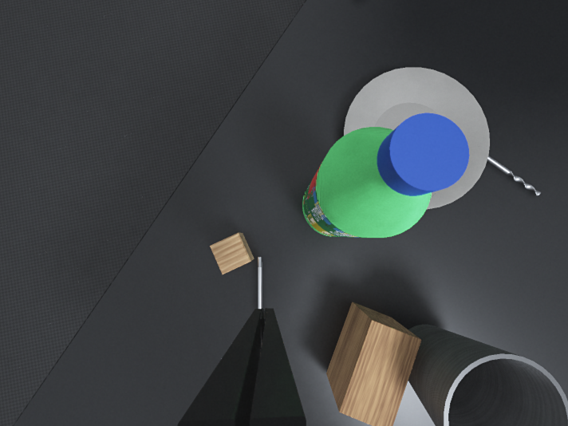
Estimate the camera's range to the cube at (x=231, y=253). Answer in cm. 23.6 cm
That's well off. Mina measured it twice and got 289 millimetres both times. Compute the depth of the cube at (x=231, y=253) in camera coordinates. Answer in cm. 28.9 cm
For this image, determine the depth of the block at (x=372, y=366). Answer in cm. 24.8 cm
